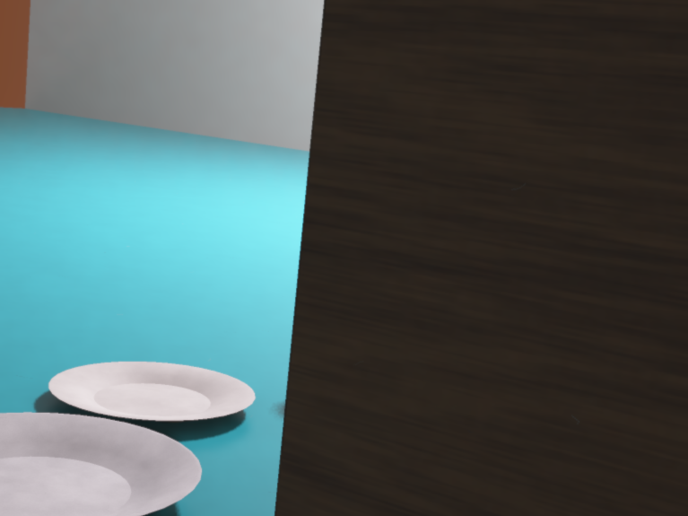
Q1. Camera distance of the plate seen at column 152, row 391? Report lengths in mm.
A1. 1086 mm.

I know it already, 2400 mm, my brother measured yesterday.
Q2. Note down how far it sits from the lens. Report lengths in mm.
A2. 2400 mm.

